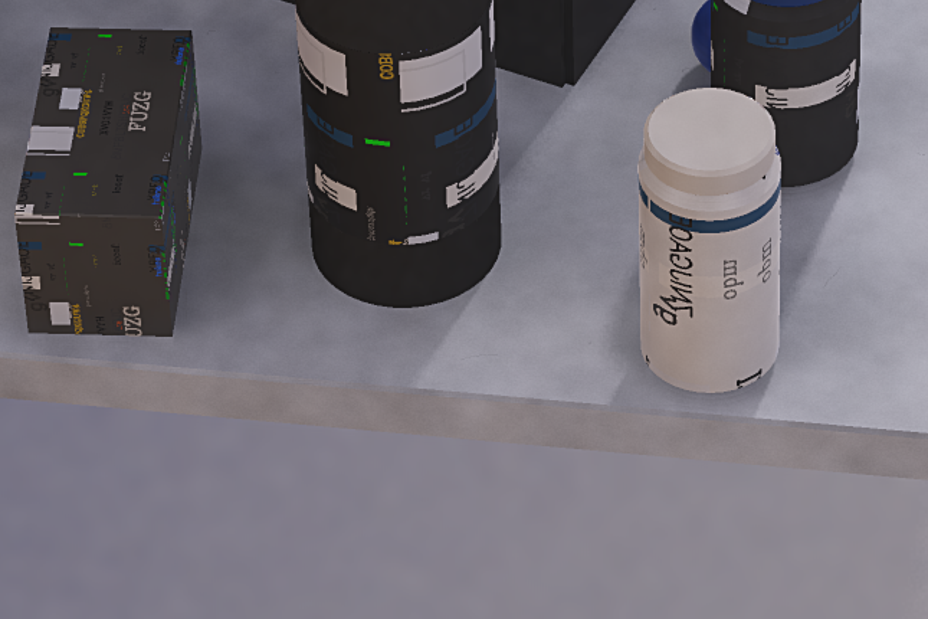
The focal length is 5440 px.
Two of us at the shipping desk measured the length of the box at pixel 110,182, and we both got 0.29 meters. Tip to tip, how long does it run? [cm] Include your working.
Real span ≈ 29.0 cm (as stated)
There's nothing to calculate: the length is 29.0 cm.
